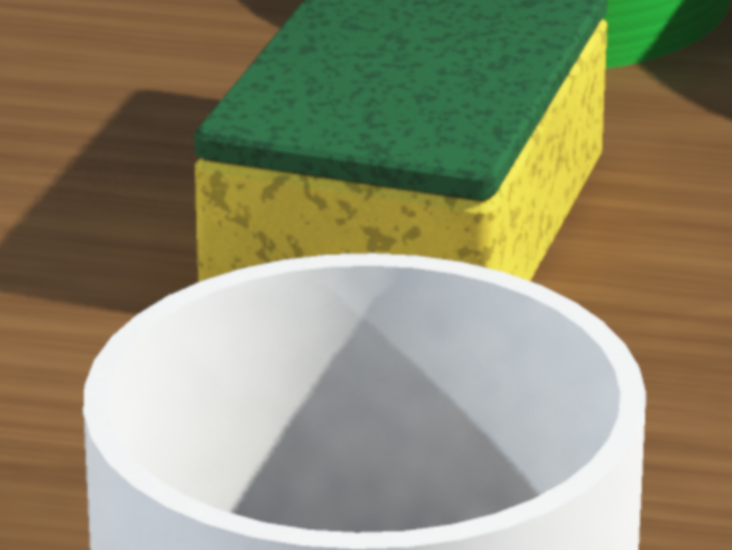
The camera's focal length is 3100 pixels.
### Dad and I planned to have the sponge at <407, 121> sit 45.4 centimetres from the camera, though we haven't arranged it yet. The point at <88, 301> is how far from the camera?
62.5 centimetres

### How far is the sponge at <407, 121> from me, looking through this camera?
60.5 centimetres

